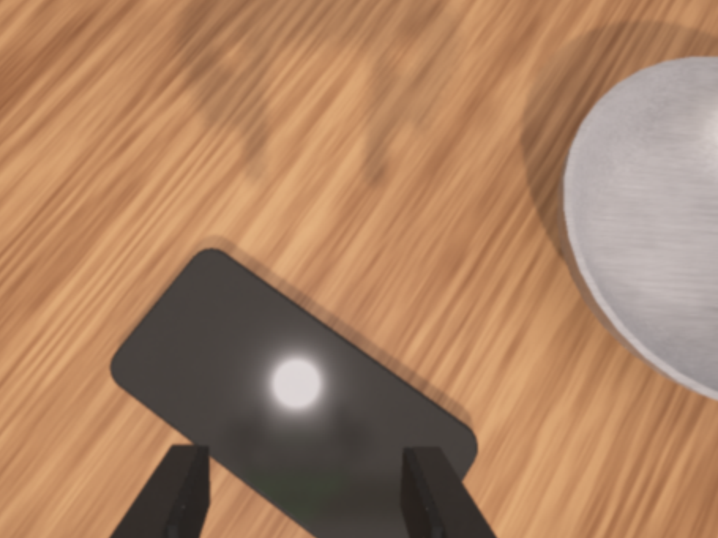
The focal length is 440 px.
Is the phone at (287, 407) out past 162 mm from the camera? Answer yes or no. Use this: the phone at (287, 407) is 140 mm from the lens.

no

